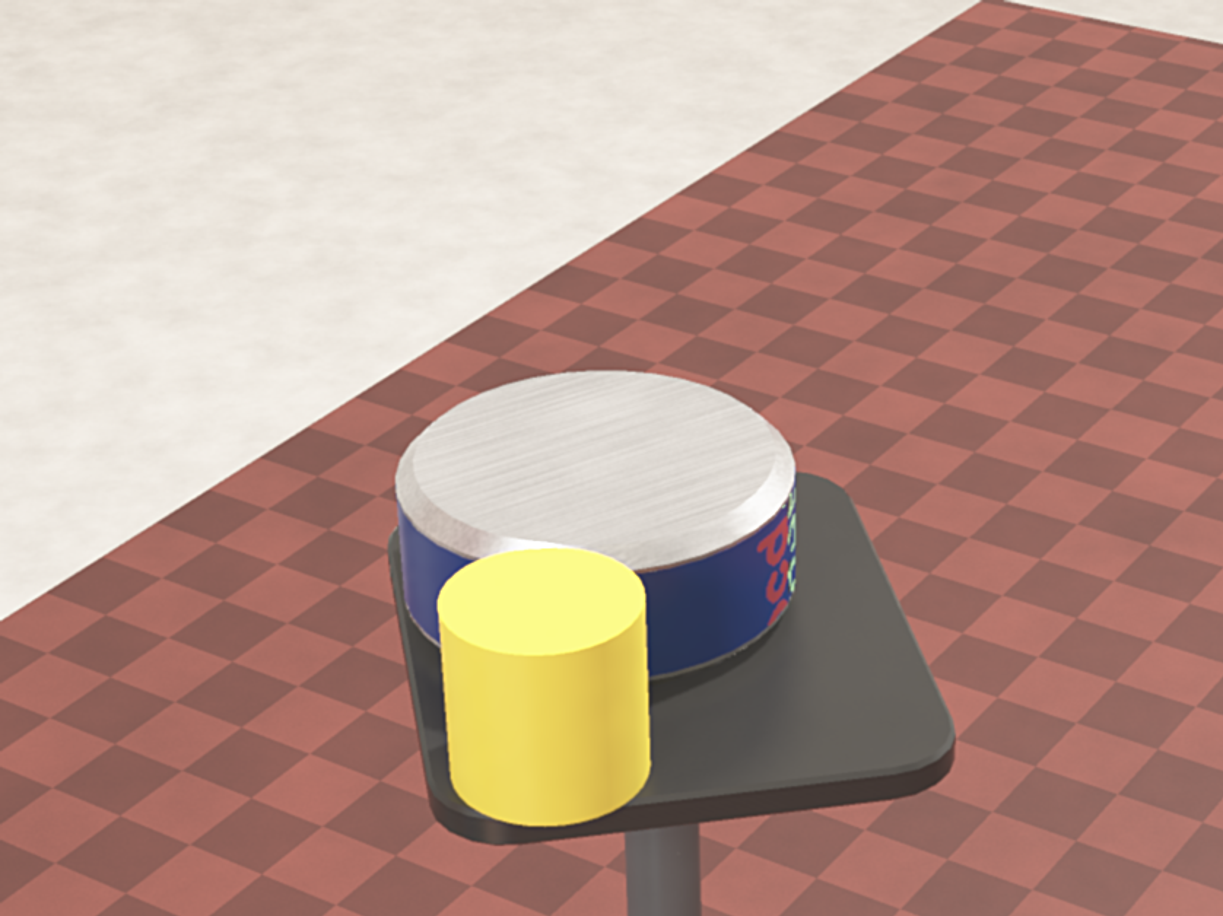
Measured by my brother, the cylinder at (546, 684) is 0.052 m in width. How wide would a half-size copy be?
0.026 m
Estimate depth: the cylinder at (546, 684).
0.743 m
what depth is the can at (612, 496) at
0.818 m
